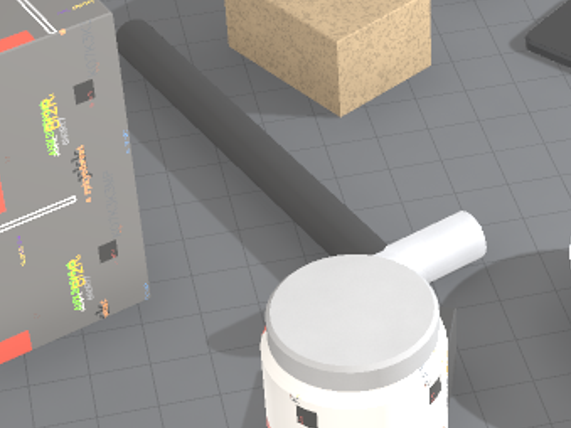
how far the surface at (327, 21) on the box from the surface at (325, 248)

About 15.6 cm

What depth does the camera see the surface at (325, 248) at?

About 104.5 cm

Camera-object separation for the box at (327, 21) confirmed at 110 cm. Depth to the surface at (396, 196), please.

About 106.1 cm

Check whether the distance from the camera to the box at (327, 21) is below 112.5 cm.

Yes

